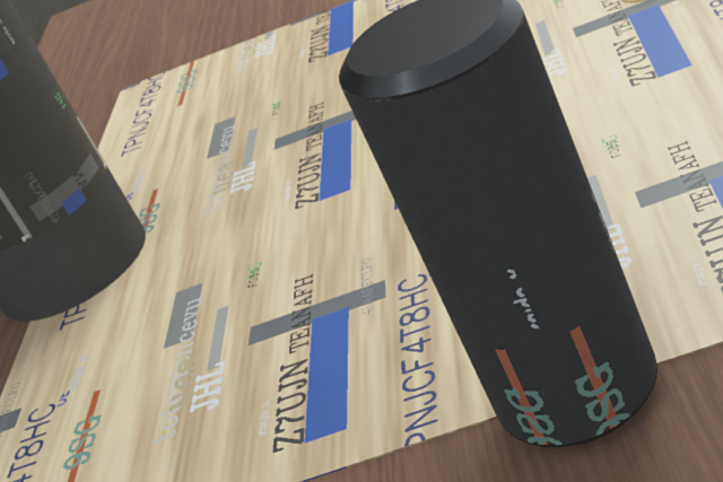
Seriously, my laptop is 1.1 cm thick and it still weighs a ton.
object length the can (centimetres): 13.8
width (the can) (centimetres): 5.1
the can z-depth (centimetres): 33.2
